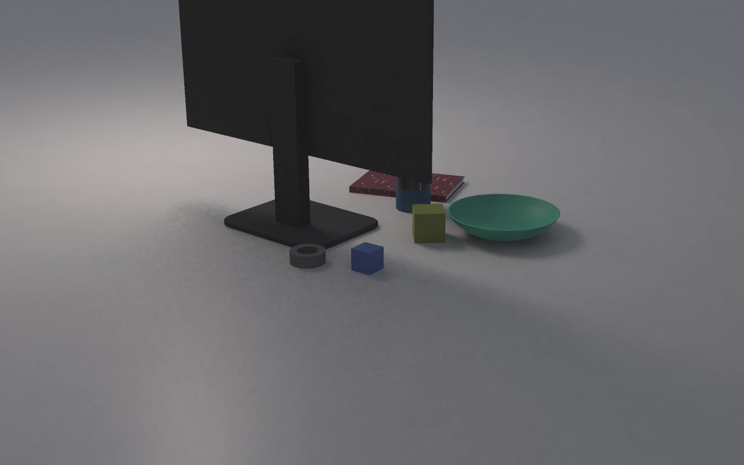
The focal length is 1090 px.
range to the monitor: 1.7 metres.
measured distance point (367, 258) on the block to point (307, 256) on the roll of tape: 0.1 metres.
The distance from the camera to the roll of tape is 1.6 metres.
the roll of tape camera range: 1.6 metres.
